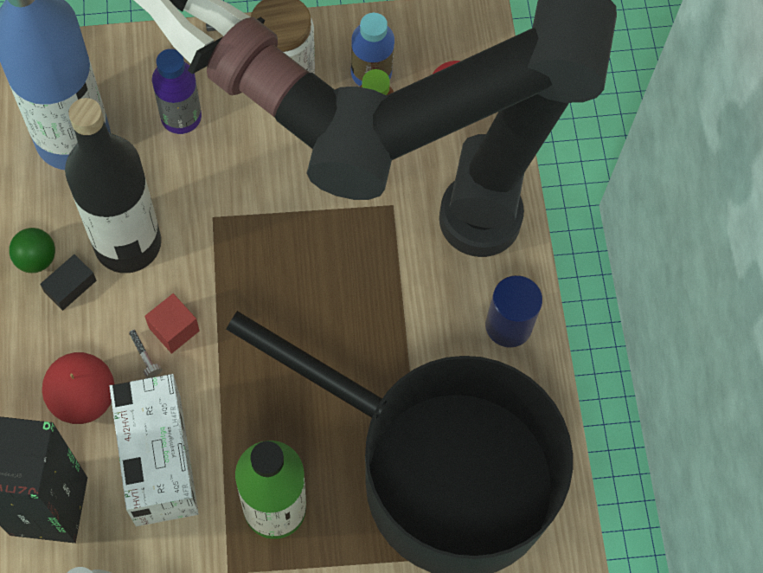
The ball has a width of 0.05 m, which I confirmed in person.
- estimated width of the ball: 0.05 m
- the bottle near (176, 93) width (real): 0.05 m
